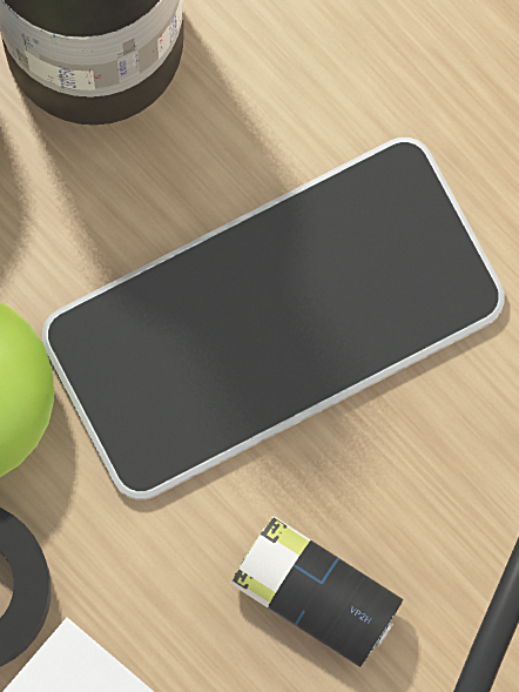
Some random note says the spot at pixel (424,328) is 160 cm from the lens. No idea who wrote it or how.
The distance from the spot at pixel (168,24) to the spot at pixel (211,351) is 11.5 cm.
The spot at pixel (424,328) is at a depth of 113.4 cm.
